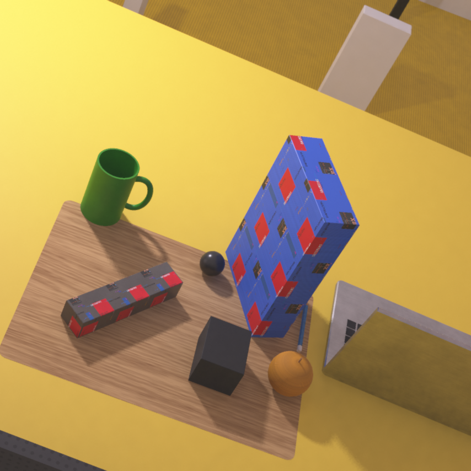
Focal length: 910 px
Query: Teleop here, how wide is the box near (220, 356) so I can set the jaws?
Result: About 0.08 metres
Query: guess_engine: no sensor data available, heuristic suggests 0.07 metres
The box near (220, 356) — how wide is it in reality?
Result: About 0.08 metres
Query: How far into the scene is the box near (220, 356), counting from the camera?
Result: About 1.35 metres
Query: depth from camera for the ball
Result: About 1.51 metres
